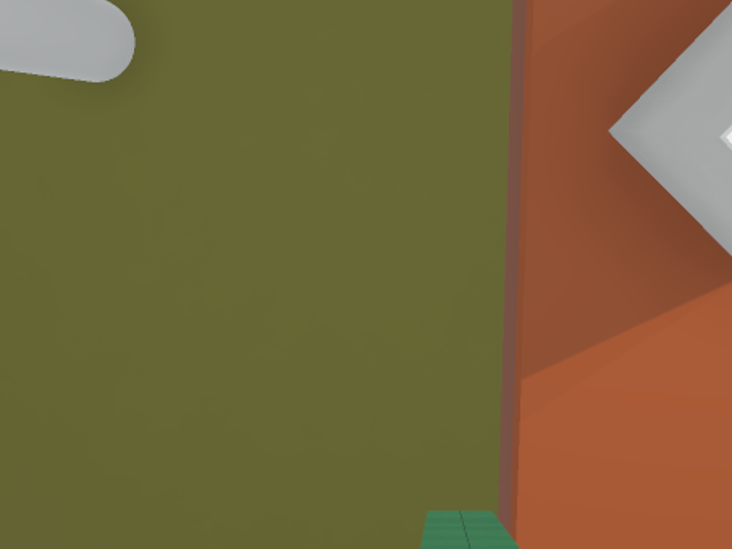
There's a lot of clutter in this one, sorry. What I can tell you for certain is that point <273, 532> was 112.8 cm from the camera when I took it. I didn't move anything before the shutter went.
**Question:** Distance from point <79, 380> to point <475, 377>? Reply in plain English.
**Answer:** Measured point to point, point <475, 377> and point <79, 380> are 47.6 cm apart.

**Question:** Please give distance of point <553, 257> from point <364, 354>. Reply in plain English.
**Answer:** In the real scene, point <553, 257> and point <364, 354> are separated by 79.1 cm, point to point.

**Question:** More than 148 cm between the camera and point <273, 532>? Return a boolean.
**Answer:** false

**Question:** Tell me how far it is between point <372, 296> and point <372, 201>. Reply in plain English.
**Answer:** The distance from point <372, 296> to point <372, 201> is 11.3 cm.

